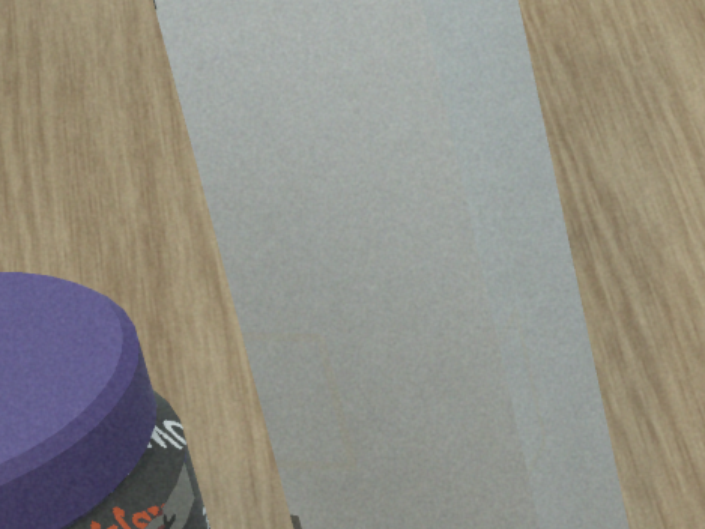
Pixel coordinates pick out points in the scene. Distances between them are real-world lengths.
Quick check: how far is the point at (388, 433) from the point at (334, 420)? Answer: Close to 1cm.
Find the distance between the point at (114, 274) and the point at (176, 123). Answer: 6.7cm
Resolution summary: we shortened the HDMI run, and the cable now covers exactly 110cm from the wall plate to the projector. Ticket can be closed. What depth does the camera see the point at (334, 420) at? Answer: Somewhere near 62cm.
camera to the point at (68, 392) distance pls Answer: 53.5cm or so.
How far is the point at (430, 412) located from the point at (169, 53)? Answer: About 7.5cm.
